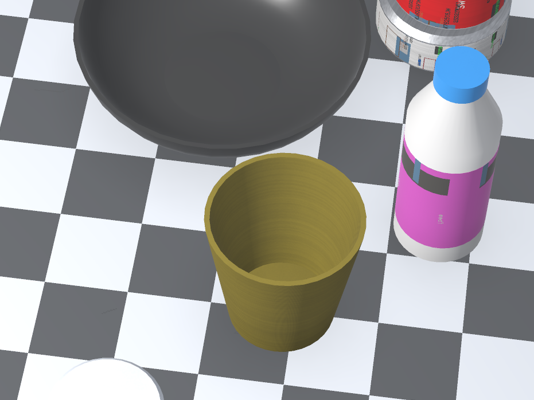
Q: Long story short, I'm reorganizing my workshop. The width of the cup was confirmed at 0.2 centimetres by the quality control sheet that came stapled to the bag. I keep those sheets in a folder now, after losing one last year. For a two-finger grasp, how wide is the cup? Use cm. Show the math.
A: 0.2 centimetres can't be right, so I'll go by the picture.
Distance: about 111.6 cm
Endpoints: (204, 221), (348, 275)
Size in pixels = sqrt((348 - 204)^2 + (275 - 221)^2) = 154 px
Focal length: about 2030 px
Physical size = distance * size in pixels / focal length = 111.6 * 154 / 2030 = 8.5 cm
